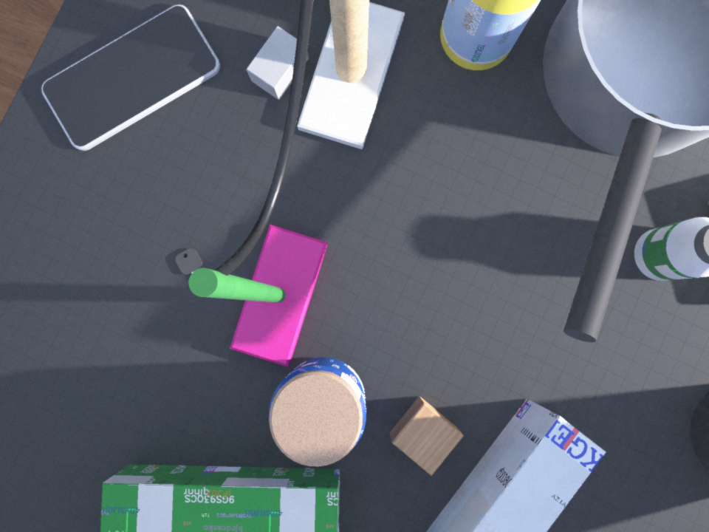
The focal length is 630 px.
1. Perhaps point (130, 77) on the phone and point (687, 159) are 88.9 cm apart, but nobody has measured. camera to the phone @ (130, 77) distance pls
54.5 cm
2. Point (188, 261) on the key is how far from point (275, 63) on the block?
18.2 cm
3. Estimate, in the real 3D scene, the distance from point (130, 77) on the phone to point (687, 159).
49 cm
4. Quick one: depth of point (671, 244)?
47.6 cm
